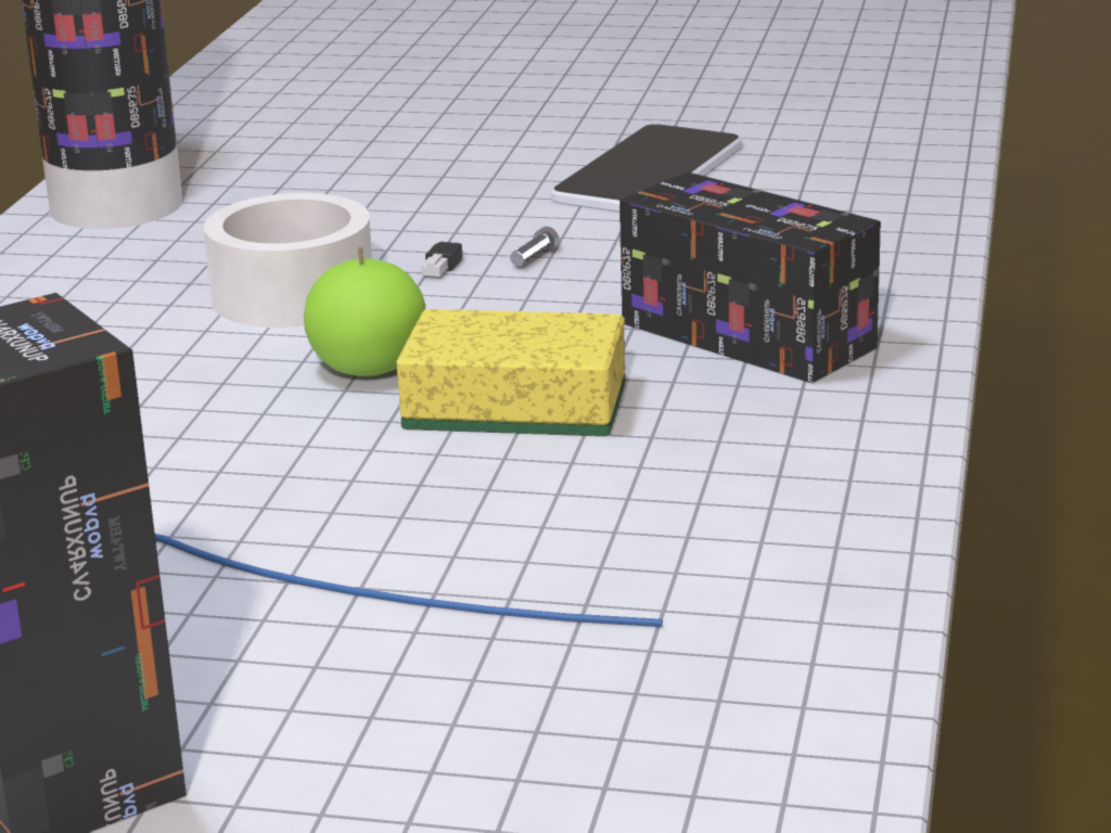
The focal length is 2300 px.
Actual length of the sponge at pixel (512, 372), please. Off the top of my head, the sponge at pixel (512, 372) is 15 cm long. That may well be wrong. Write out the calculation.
Distance from the camera ≈ 120.1 cm
Endpoints: (397, 369), (624, 375)
Size in the image = sqrt((624 - 397)^2 + (375 - 369)^2) = 227 px
Actual size = distance from the camera * size in the image / focal length = 120.1 * 227 / 2300 = 11.9 cm
